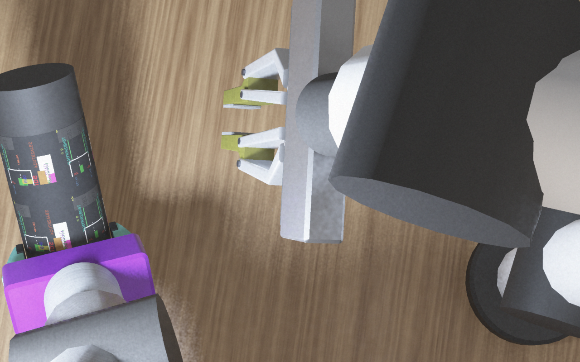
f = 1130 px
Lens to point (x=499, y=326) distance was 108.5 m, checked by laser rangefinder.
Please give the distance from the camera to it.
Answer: 108.5 m can't be right. It looks like about 108.5 cm.
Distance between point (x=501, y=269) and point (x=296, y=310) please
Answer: It's about 20.8 cm.
